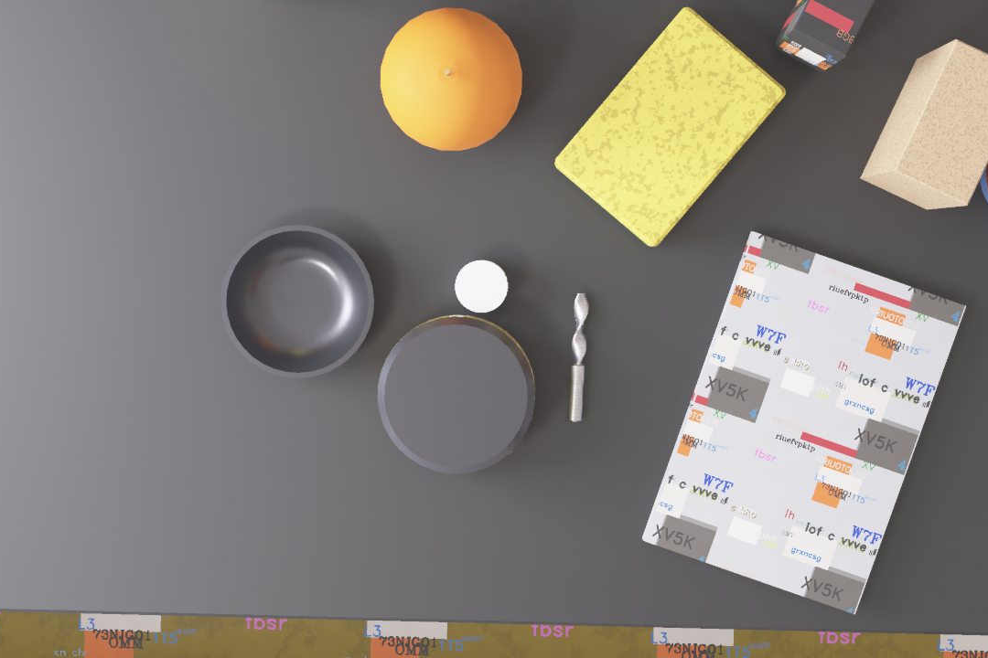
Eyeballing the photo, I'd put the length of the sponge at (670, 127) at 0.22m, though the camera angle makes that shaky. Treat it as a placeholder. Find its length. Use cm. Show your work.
Depth ~ 99.1 cm
Endpoints: (602, 207), (737, 48)
Size in pixels = sqrt((737 - 602)**2 + (207 - 48)**2) = 209 px
Focal length ~ 1850 px
True size = depth * size in pixels / focal length = 99.1 * 209 / 1850 = 11.2 cm
